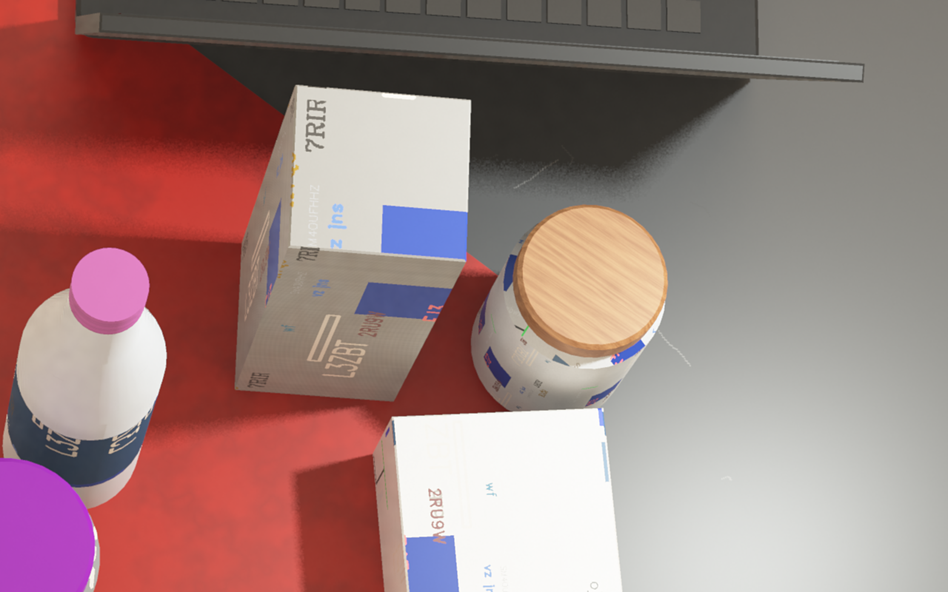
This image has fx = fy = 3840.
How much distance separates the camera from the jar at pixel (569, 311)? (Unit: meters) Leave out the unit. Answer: 1.64
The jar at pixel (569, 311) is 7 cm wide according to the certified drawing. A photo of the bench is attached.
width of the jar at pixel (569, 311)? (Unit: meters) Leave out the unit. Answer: 0.07
